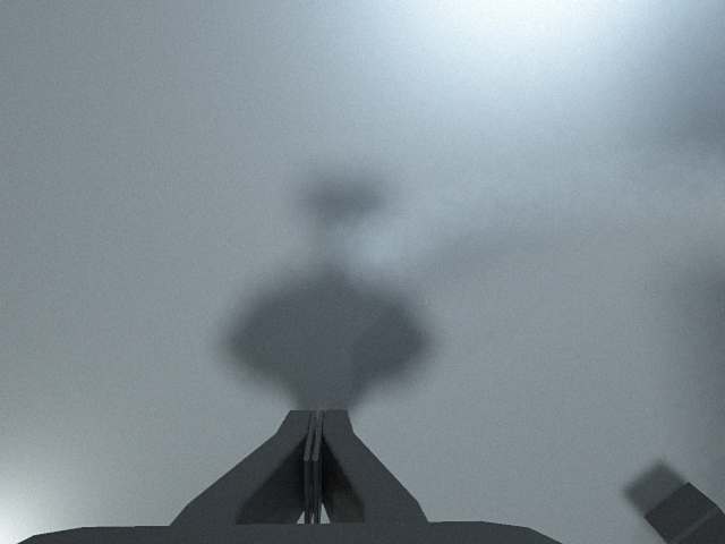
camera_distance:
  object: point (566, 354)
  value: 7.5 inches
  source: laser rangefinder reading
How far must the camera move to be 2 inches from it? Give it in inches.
5.5 inches.
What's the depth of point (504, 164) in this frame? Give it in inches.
7.1 inches.
